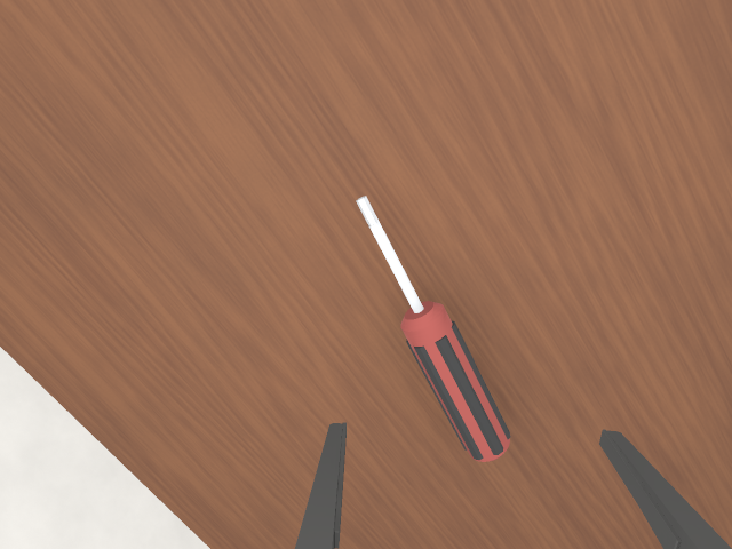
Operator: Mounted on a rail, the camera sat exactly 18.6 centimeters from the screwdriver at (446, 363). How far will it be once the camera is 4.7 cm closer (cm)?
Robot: 13.9 cm
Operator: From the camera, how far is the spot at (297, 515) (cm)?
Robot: about 23.9 cm
